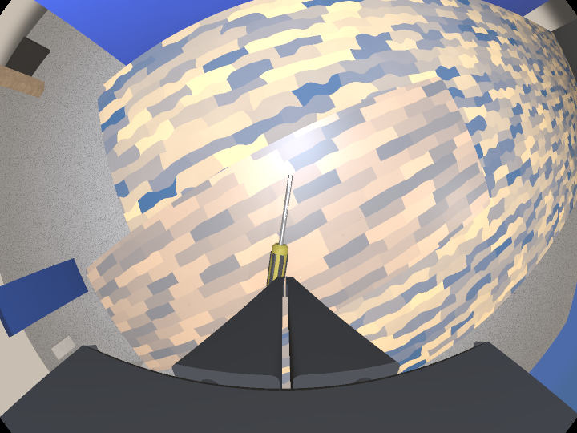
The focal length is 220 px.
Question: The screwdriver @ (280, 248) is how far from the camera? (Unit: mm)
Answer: approx. 234 mm

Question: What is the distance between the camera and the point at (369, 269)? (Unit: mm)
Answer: approx. 259 mm

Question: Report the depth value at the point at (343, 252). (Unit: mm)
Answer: approx. 256 mm

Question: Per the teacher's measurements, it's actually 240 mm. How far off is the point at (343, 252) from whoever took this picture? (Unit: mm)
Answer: 240 mm

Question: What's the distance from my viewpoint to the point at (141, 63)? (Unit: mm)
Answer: approx. 210 mm

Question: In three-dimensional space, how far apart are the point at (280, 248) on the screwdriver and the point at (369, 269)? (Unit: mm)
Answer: approx. 111 mm

